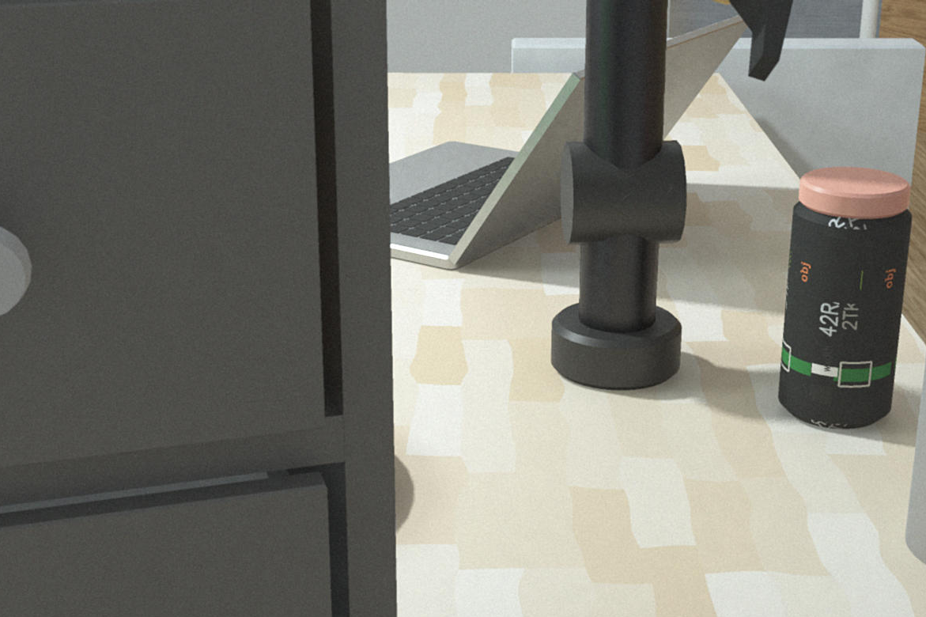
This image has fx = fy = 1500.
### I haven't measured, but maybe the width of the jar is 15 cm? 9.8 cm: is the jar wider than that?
No.

